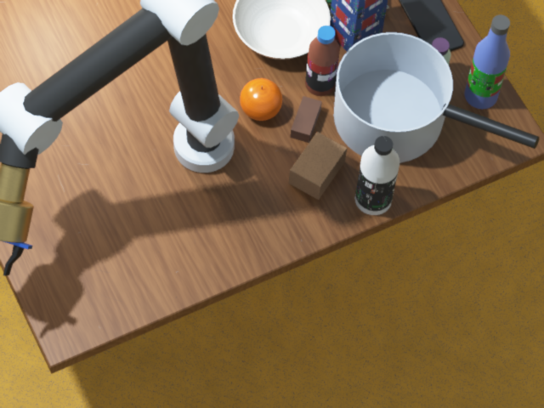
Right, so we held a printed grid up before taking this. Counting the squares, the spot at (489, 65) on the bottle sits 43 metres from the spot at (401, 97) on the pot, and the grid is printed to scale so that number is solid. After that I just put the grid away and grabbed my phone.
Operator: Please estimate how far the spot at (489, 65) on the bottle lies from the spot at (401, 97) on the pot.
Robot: About 0.19 metres, going by the photo. Is 43 metres a typo?
